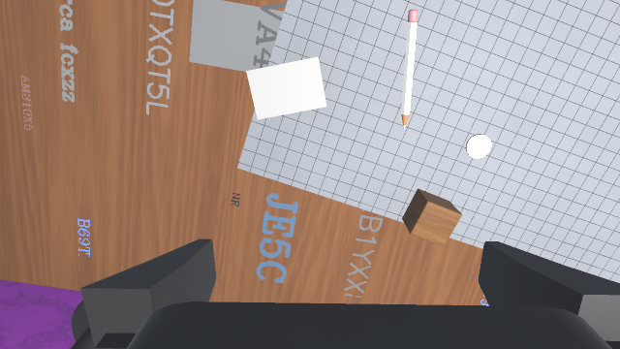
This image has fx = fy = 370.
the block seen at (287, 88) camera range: 27.7 centimeters.
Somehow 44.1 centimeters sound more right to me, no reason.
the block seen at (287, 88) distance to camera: 27.7 centimeters.
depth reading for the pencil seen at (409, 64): 28.8 centimeters.
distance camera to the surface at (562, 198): 32.7 centimeters.
